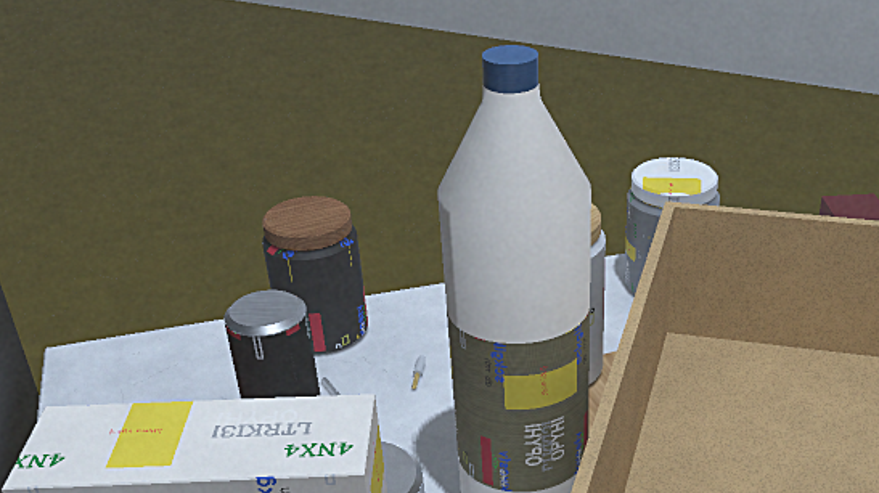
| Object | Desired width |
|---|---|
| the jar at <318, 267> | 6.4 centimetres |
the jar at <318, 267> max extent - 12.5 centimetres
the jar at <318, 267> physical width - 7.2 centimetres
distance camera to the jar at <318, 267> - 86.9 centimetres
